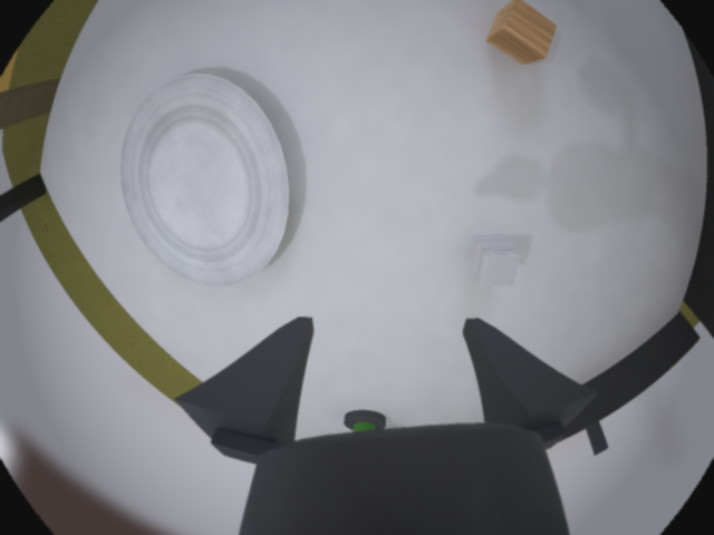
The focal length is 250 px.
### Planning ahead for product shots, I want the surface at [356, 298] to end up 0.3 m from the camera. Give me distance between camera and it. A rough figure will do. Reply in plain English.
Somewhere near 0.29 m.

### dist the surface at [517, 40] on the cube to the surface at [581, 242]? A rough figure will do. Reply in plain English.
0.24 m or so.

